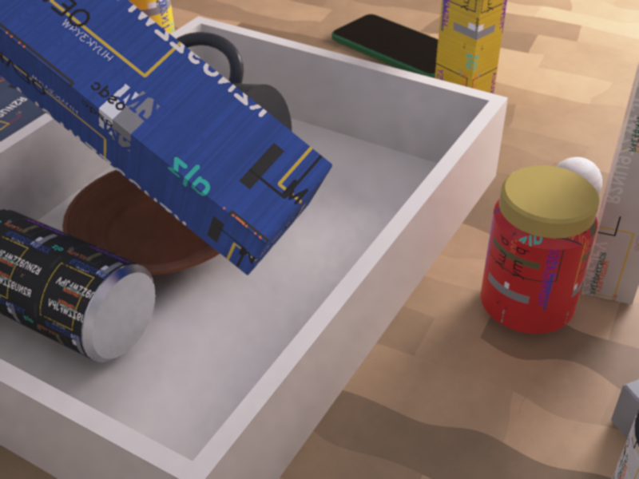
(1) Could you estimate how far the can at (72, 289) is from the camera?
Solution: around 49.3 cm
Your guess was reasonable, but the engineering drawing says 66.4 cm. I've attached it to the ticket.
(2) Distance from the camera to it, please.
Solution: 66.4 cm
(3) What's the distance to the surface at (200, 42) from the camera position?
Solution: around 80.6 cm
